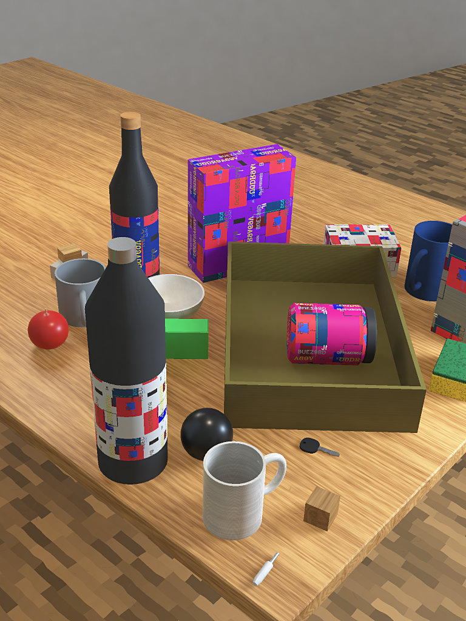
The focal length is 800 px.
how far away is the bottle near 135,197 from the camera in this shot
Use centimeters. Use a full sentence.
Seen from the camera, the bottle near 135,197 lies at a depth of 122.1 centimeters.
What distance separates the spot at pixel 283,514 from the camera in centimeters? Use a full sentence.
Seen from the camera, the spot at pixel 283,514 lies at a depth of 94.3 centimeters.
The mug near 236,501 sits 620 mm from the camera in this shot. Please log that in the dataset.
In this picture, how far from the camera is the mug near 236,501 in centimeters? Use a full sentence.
Along the camera's viewing axis, the mug near 236,501 is 62 centimeters out.
